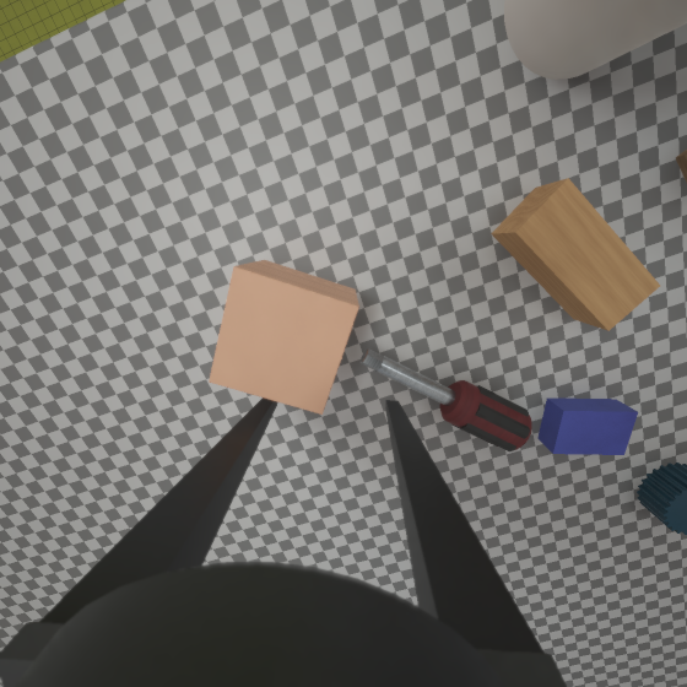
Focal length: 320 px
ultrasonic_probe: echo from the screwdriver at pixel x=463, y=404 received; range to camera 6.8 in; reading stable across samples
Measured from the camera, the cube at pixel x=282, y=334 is 5.3 in away.
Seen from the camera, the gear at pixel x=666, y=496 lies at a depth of 7.9 in.
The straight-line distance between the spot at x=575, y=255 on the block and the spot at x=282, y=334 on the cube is 5.5 in.
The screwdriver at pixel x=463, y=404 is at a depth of 6.8 in.
